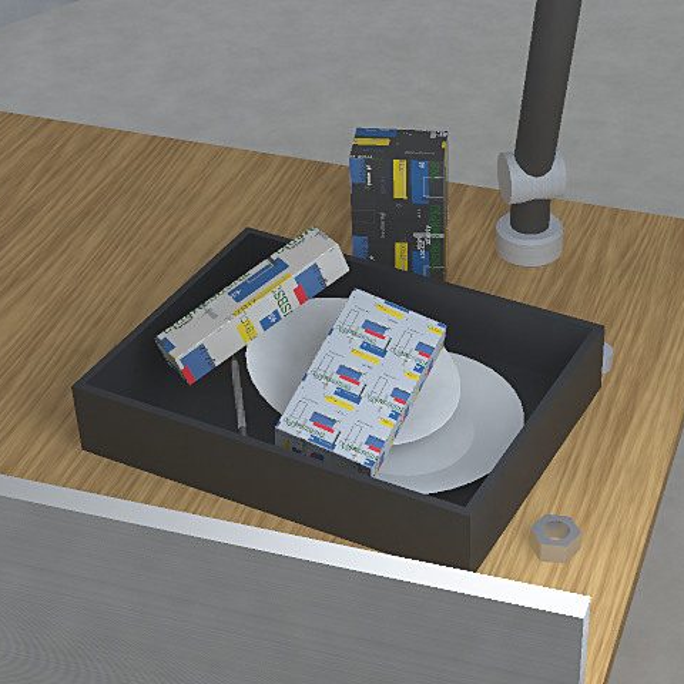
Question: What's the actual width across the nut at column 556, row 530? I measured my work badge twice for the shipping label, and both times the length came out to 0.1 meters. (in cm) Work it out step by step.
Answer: Depth ≈ 142.8 cm
Edges: (531, 536), (581, 541)
Apparent span = √((581 - 531)² + (541 - 536)²) = 50 px
Focal length ≈ 1660 px
Real span = depth · apparent span / focal length = 142.8 · 50 / 1660 = 4.3 cm
